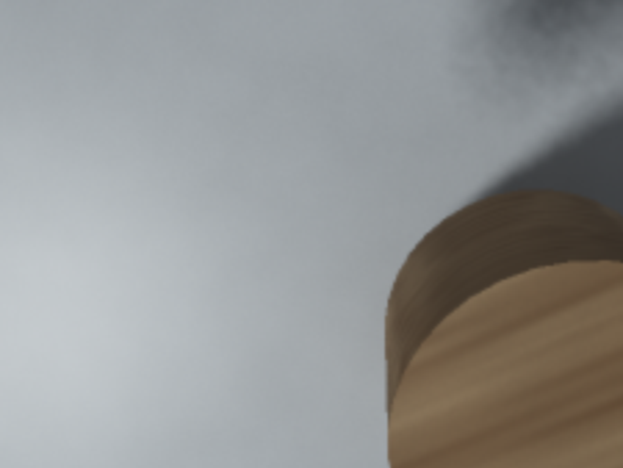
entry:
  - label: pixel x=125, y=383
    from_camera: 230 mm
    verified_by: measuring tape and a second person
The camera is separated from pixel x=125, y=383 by 230 mm.
